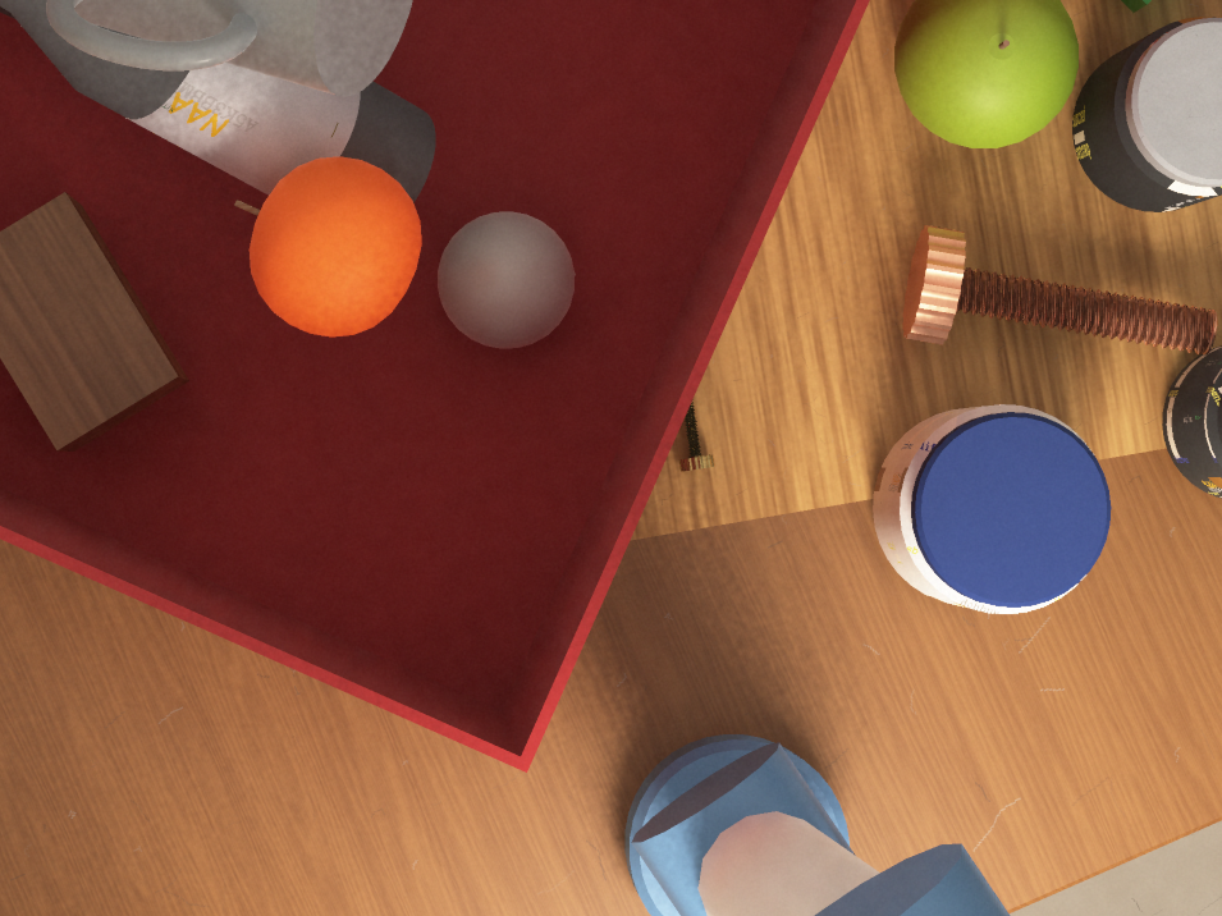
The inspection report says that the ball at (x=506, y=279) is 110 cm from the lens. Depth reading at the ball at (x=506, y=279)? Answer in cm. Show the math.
Distance ≈ 110.0 cm (as stated)
There's nothing to calculate: the depth is 110.0 cm.
